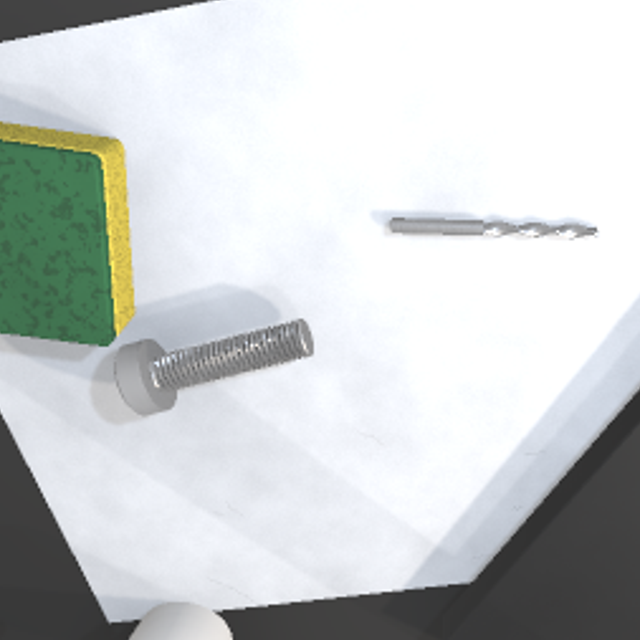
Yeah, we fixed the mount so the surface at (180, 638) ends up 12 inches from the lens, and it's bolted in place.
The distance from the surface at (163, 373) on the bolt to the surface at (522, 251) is 5 inches.
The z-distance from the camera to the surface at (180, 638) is 12 inches.
